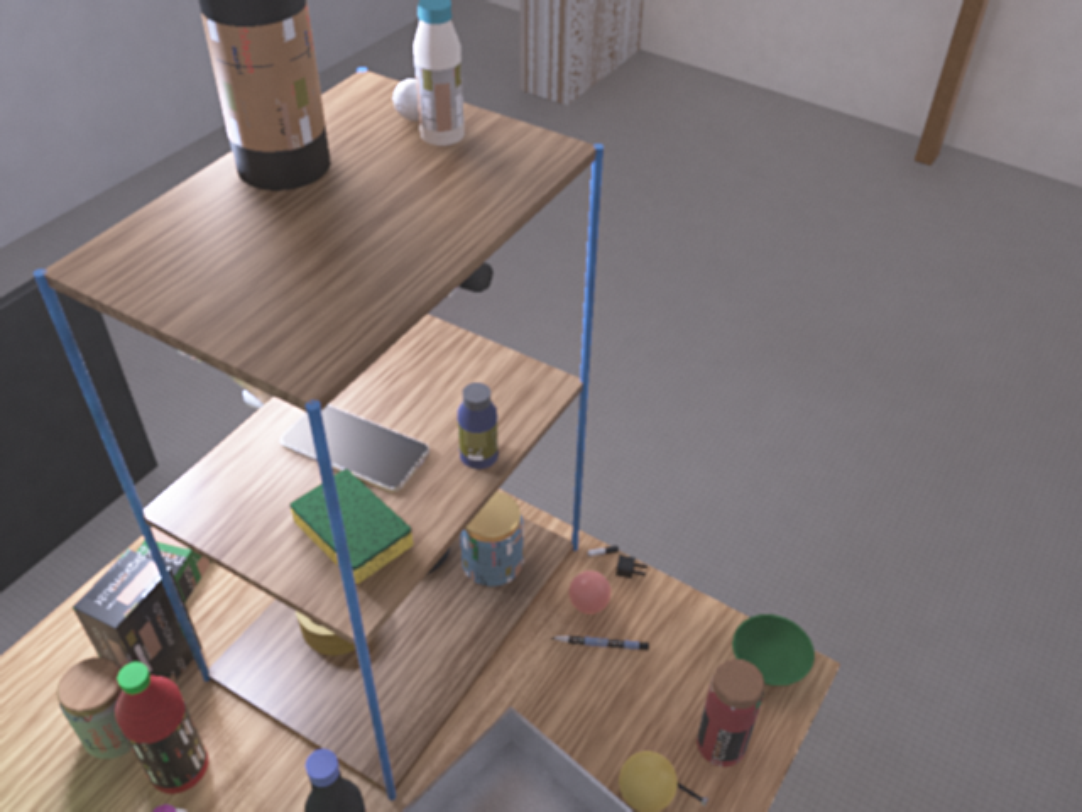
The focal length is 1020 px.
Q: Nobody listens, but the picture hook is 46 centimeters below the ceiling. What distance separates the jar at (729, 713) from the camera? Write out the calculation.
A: Actual size: about 5.5 cm
Endpoints: (706, 705), (754, 720)
Size in the image = sqrt((754 - 706)^2 + (720 - 705)^2) = 50 px
Distance from the camera = focal length * actual size / size in the image = 1020 * 5.5 / 50 = 112.2 cm
